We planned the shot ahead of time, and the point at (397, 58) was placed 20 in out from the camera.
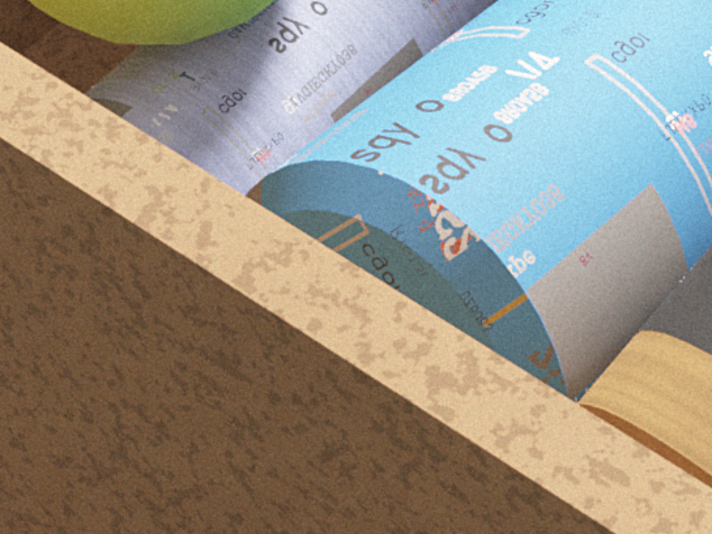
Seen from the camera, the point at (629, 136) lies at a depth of 17.4 in.
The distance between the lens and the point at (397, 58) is 20 in.
